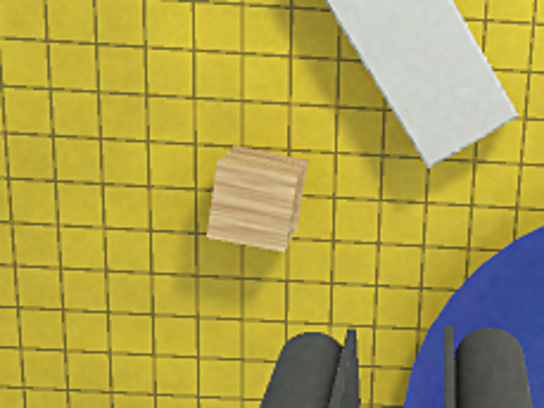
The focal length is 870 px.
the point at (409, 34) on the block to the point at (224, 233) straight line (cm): 10.5
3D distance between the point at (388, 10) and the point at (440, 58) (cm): 2.6
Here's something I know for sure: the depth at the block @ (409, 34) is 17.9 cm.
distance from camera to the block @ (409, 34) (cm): 17.9
